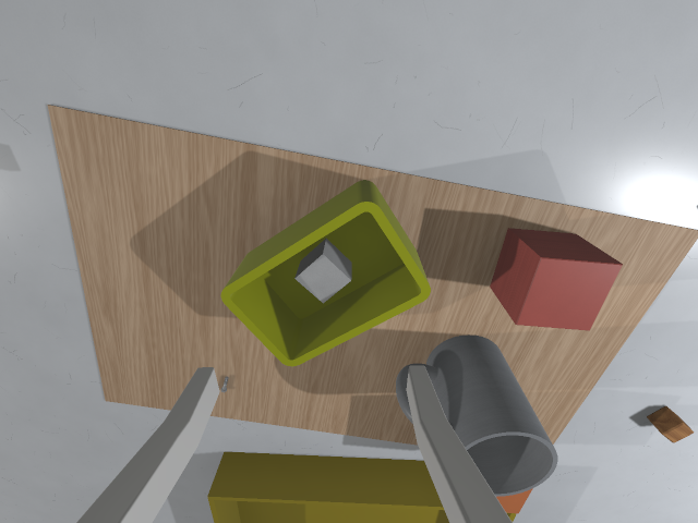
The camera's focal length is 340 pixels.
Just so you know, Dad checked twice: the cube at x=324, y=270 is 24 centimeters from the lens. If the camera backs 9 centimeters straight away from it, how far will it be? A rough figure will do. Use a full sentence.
That comes to 33 centimeters.
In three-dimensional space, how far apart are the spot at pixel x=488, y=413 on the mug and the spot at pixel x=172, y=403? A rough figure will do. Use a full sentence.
The vector from the spot at pixel x=488, y=413 on the mug to the spot at pixel x=172, y=403 has a length of 30 centimeters.
